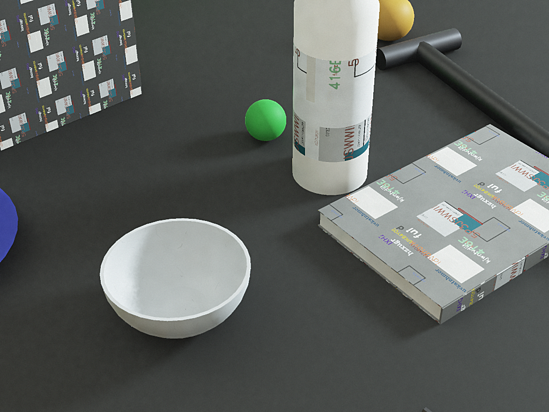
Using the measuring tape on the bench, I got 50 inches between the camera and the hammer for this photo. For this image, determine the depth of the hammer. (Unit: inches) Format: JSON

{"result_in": 50}

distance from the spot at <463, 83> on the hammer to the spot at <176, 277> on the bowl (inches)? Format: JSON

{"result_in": 21.2}

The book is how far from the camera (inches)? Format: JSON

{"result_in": 40.7}

